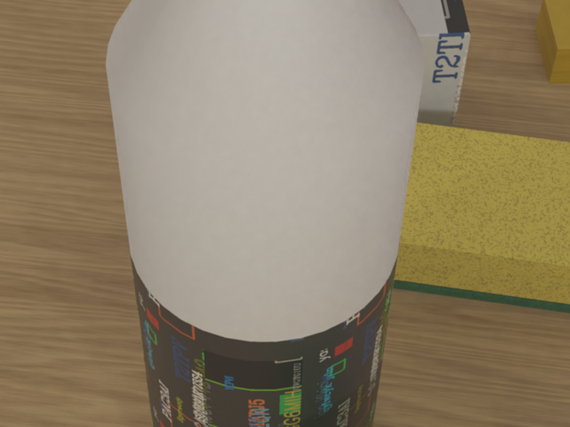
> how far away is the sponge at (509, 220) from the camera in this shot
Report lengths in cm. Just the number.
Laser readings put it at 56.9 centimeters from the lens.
56.9
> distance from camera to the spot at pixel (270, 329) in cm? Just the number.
38.3
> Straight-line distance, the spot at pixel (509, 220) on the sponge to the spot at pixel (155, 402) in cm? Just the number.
19.2
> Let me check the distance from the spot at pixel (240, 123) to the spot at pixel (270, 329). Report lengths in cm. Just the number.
8.4
